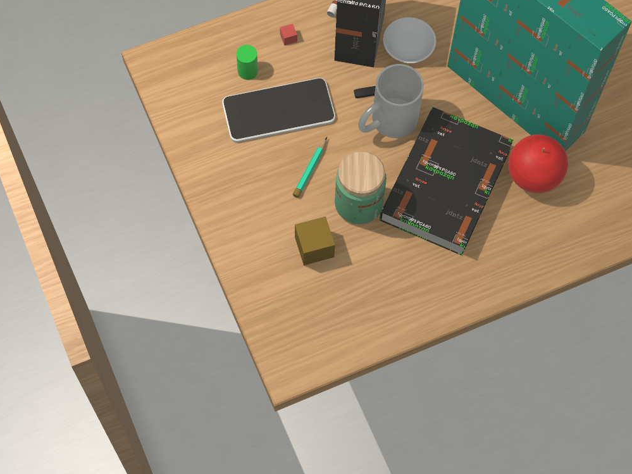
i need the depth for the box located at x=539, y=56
About 5.8 feet.
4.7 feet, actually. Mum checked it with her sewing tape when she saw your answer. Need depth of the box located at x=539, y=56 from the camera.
It's 4.7 feet.
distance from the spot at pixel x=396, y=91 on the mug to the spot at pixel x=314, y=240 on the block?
0.7 feet
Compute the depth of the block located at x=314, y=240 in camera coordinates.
Depth: 4.8 feet.
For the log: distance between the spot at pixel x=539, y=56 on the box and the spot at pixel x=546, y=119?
It comes to 0.3 feet.
